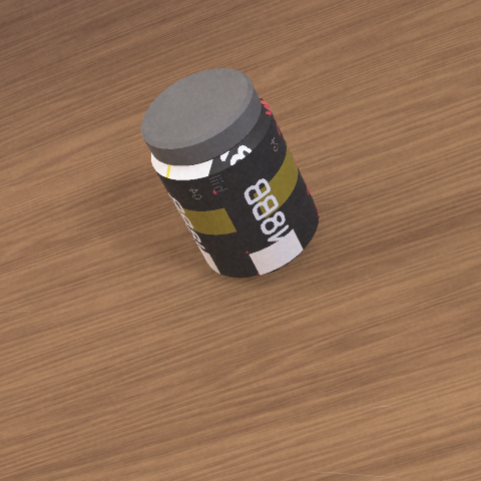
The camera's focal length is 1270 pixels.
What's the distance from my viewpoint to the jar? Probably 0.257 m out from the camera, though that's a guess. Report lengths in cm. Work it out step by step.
Real size ≈ 10.9 cm
Opposite edges: (182, 79), (277, 269)
Size in pixels = √((277 − 182)² + (269 − 79)²) = 212 px
Depth = focal length × real size ÷ size in pixels = 1270 × 10.9 ÷ 212 = 65.3 cm
